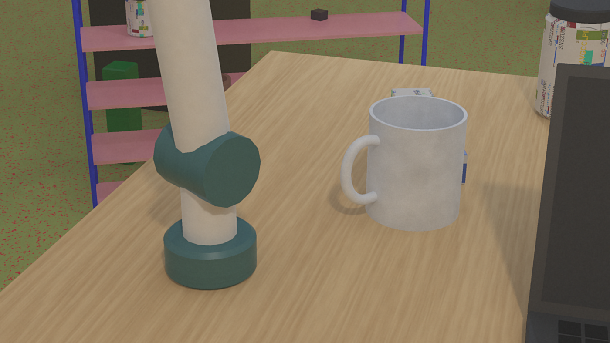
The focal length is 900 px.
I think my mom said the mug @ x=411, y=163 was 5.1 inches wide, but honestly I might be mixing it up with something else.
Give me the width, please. 4.4 inches or so.
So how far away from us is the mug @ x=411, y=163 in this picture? The mug @ x=411, y=163 sits about 31.4 inches away.
